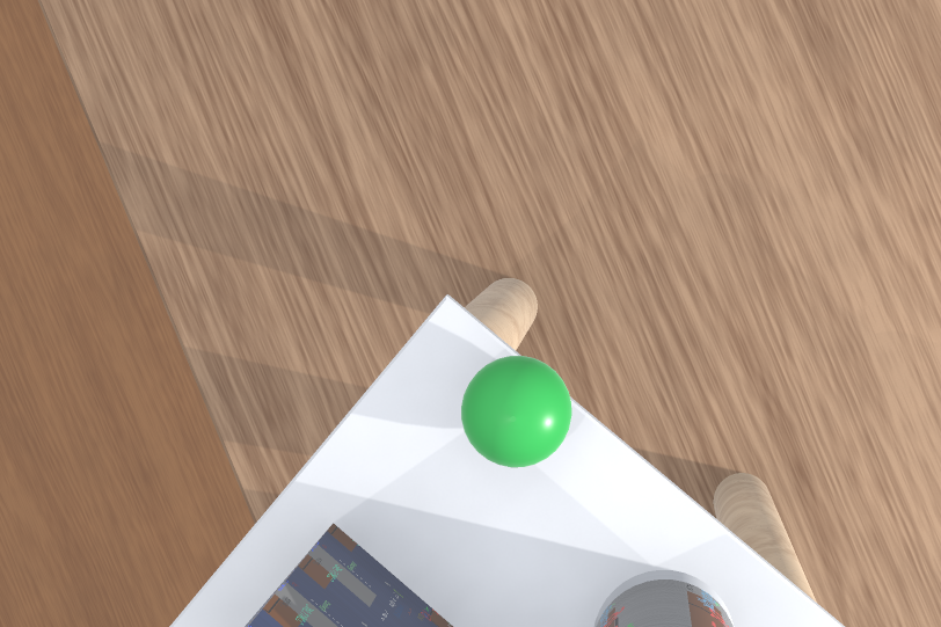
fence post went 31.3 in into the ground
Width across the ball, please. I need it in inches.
1.4 in

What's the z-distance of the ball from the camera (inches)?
23.7 in

